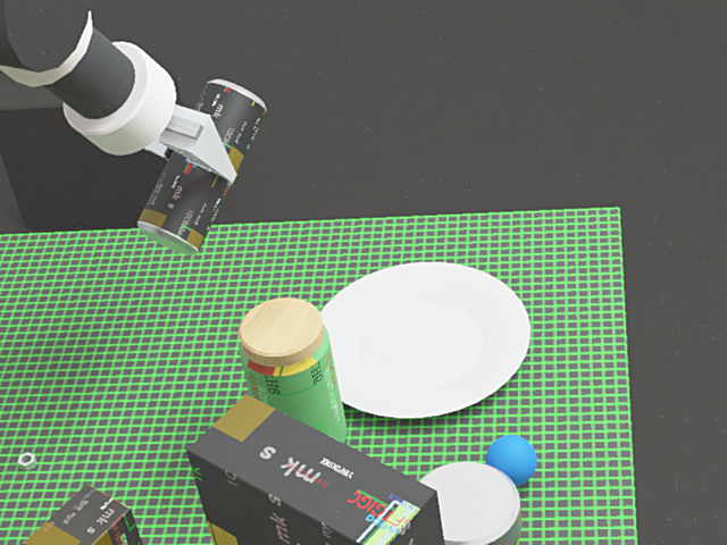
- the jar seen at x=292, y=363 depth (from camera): 50 inches
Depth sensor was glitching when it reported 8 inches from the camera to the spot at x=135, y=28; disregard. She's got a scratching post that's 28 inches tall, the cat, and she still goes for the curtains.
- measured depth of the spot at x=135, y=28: 142 inches
